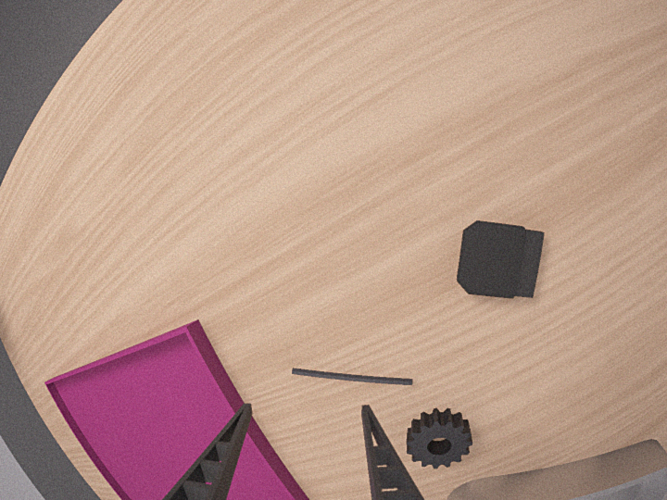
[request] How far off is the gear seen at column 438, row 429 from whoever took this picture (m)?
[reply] 0.161 m.
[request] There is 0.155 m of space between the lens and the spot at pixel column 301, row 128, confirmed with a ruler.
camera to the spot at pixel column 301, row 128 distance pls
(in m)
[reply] 0.155 m.
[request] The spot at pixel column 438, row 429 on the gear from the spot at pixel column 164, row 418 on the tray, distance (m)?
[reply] 0.193 m.
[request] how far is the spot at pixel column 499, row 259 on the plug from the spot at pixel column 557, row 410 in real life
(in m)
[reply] 0.103 m.
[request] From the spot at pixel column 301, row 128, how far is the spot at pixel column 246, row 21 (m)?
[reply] 0.072 m.
